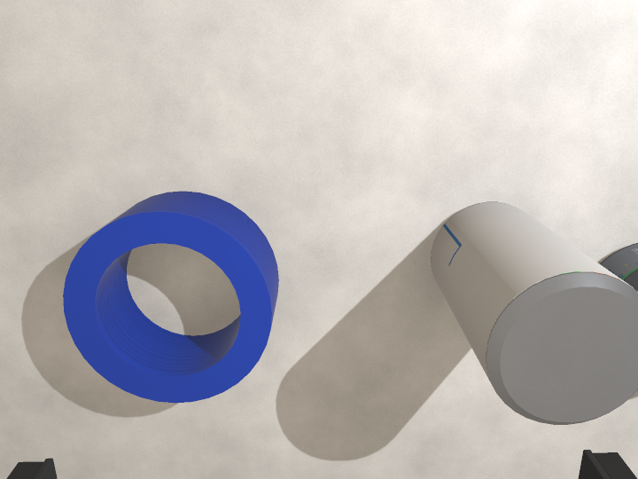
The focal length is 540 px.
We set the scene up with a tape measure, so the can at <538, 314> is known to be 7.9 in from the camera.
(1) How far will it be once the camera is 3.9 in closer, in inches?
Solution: 4 in
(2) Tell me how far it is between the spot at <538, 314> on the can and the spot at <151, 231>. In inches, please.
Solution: Around 7.1 in
